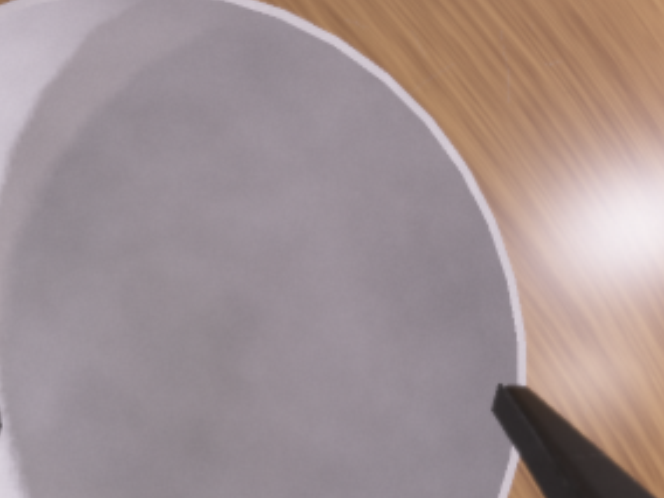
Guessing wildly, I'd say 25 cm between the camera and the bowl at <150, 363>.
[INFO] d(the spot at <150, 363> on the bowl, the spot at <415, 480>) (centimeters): 8.9
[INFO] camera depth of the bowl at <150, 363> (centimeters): 19.9
